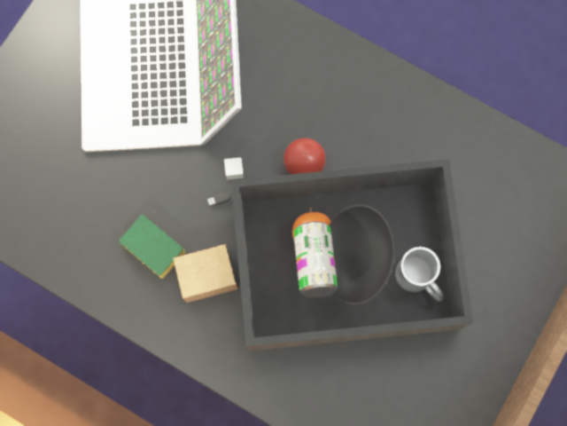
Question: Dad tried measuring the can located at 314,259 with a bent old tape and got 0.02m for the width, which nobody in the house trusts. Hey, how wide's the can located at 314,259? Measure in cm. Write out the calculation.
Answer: Depth: about 155.3 cm
Edges: (296, 261), (333, 257)
Size in pixels = sqrt((333 - 296)^2 + (261 - 257)^2) = 37 px
Focal length: about 890 px
Real size = depth * size in pixels / focal length = 155.3 * 37 / 890 = 6.5 cm
